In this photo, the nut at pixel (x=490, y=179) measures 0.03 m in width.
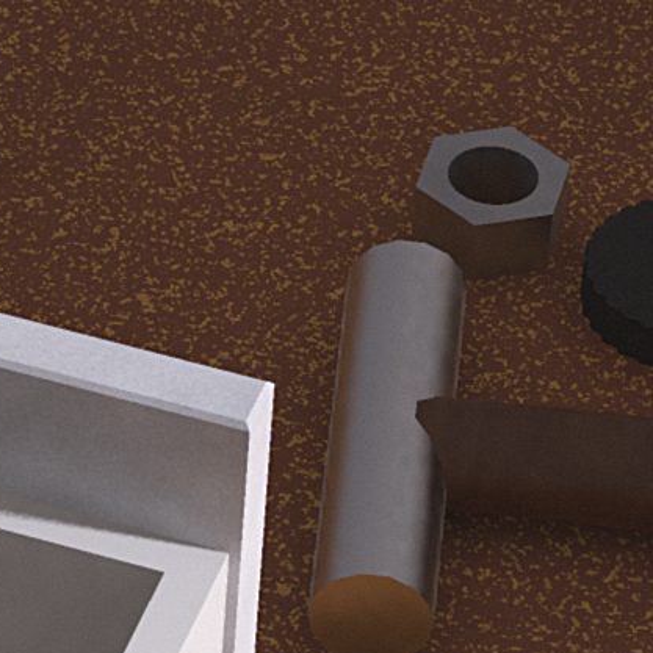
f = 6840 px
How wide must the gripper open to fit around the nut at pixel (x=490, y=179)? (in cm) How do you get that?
Physical span = 3.0 cm (your figure)
There's nothing to calculate: the width is 3.0 cm.
